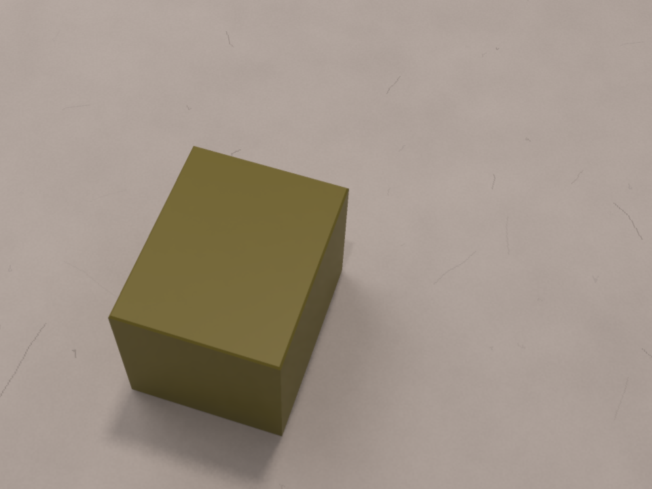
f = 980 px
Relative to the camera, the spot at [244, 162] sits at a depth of 273 millimetres.
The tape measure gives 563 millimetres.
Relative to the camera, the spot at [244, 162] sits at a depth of 563 millimetres.
